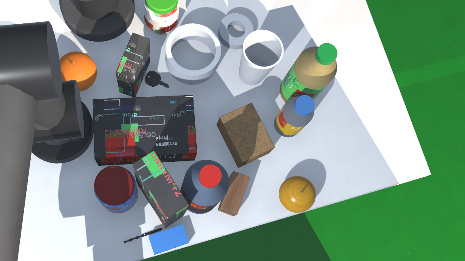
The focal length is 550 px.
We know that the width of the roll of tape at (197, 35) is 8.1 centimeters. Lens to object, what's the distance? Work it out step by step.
Real span = 8.1 cm (your figure)
Endpoints: (165, 54), (220, 54)
Span in the image = 220 - 165 = 55 px
Distance = focal length · real span / span in the image = 550 · 8.1 / 55 = 81.0 cm
